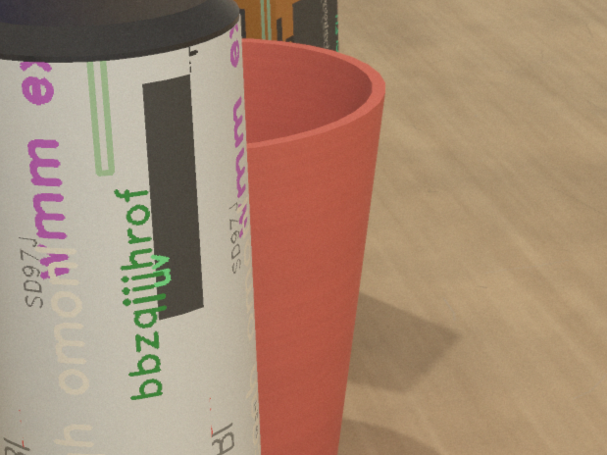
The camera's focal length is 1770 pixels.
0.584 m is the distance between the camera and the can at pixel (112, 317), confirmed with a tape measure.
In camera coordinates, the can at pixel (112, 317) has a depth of 0.584 m.
